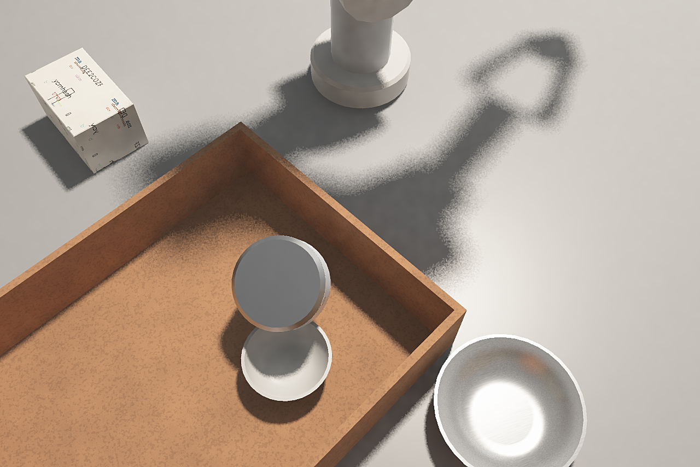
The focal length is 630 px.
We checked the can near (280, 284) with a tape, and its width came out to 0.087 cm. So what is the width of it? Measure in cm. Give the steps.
0.087 cm can't be right, so I'll go by the picture.
Depth: about 55.5 cm
Edge pixels: (232, 283), (330, 283)
Size in the image = 330 - 232 = 98 px
Physical size = depth * size in the image / focal length = 55.5 * 98 / 630 = 8.6 cm
